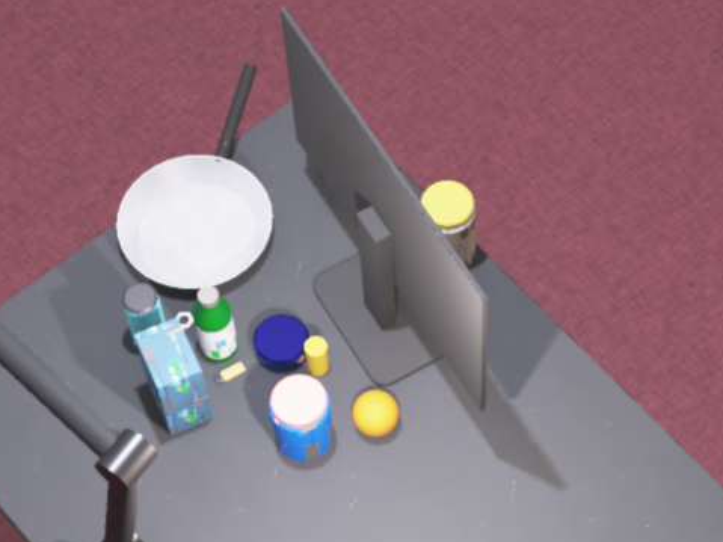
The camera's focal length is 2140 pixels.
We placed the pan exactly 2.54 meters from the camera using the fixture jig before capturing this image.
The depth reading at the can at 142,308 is 2.37 meters.
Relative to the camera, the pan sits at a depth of 2.54 meters.
